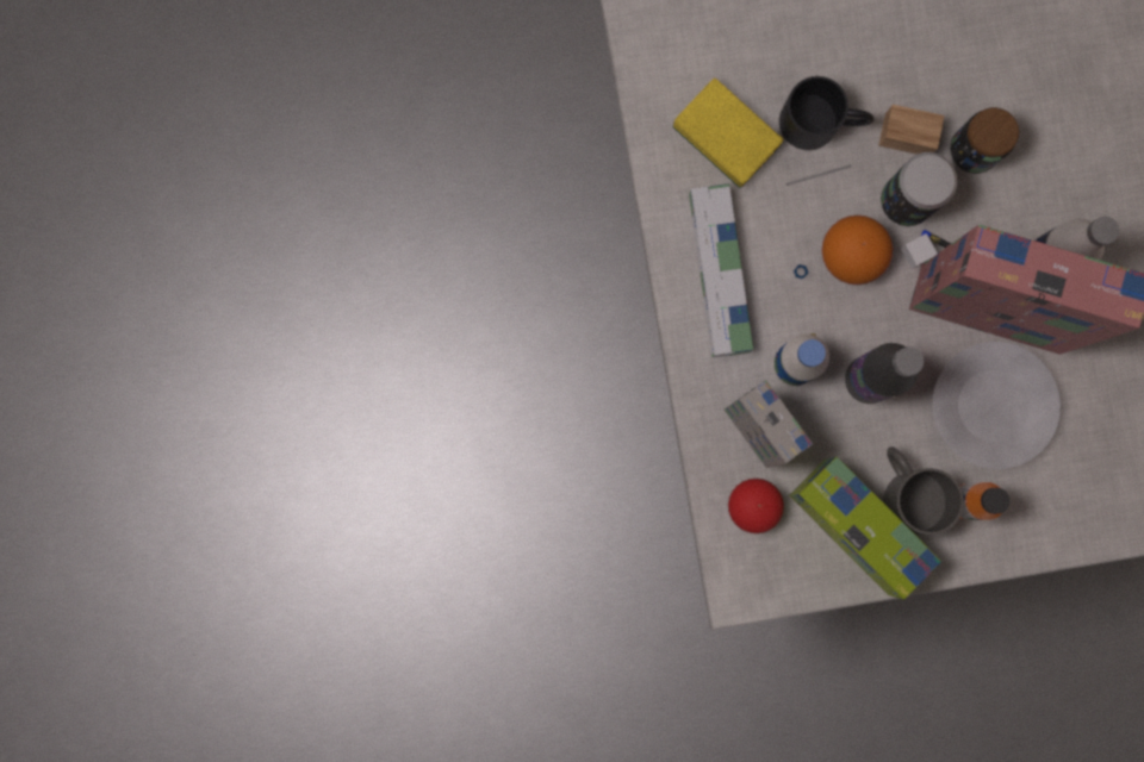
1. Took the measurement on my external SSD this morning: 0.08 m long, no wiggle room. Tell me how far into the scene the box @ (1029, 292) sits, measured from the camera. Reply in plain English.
About 1.72 m.
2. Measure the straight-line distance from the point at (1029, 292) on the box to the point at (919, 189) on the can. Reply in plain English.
Somewhere around 0.22 m.
